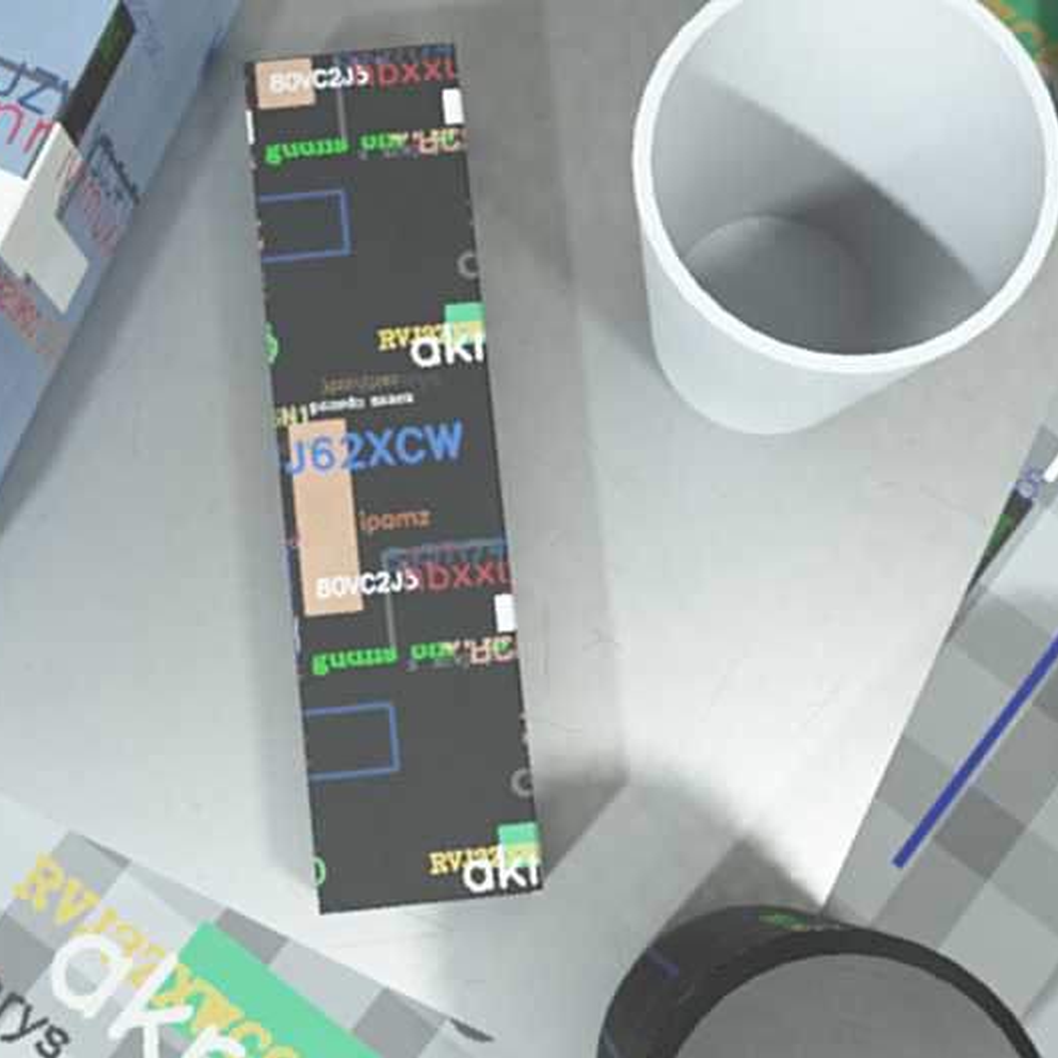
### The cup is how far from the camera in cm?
About 41.7 cm

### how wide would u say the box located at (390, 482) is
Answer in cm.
About 4.6 cm

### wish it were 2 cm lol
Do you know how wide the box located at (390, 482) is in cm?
About 4.6 cm

